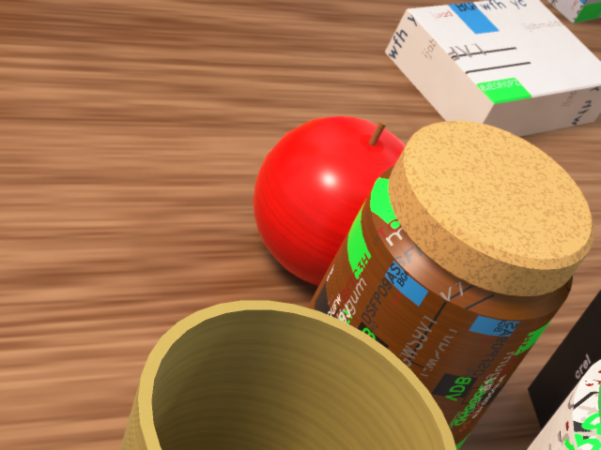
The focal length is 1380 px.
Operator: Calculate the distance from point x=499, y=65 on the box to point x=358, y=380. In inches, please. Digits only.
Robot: 12.6
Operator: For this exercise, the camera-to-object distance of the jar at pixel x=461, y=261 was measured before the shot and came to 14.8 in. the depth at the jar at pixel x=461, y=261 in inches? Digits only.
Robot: 14.8
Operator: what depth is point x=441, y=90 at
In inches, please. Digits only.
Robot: 24.8
